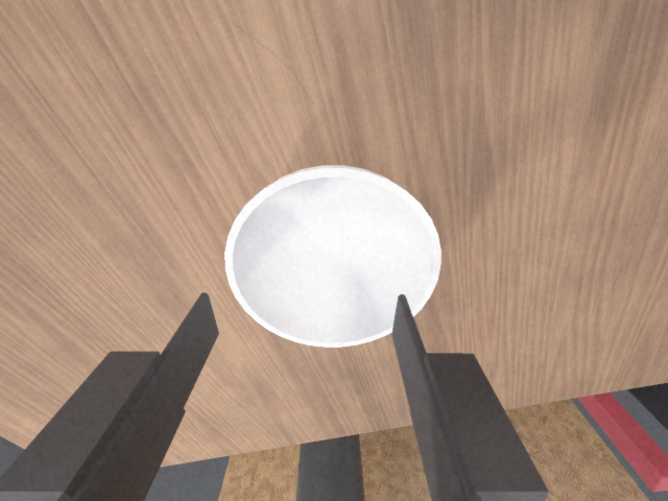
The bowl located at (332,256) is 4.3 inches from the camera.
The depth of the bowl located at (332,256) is 4.3 inches.
